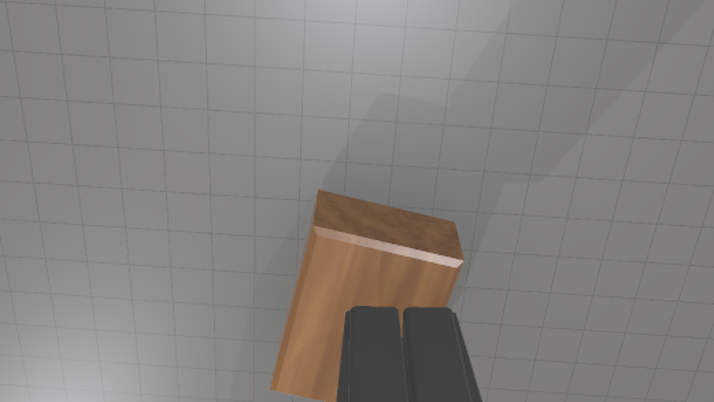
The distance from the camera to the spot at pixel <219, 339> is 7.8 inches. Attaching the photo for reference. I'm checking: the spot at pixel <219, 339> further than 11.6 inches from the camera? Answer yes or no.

No

